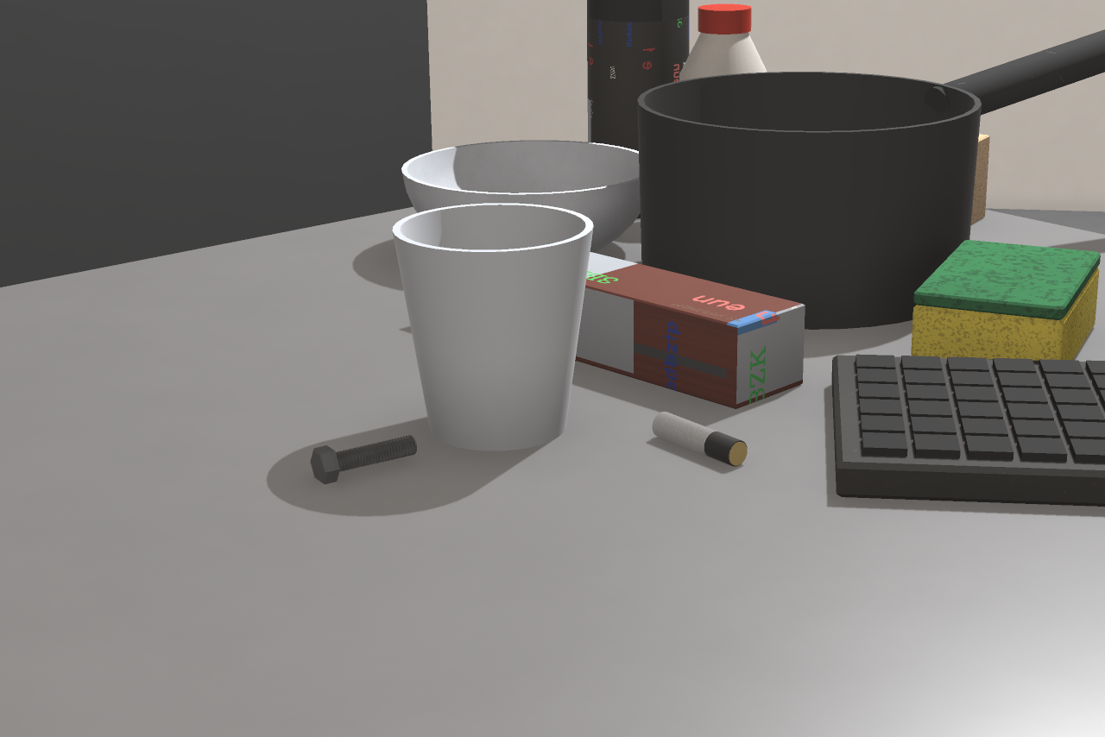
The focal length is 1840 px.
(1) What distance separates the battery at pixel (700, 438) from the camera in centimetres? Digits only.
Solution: 71.3
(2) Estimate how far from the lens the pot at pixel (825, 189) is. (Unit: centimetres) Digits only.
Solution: 84.9
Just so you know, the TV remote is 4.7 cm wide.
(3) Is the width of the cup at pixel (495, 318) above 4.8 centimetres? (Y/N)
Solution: Y
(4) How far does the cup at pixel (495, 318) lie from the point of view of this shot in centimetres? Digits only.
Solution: 70
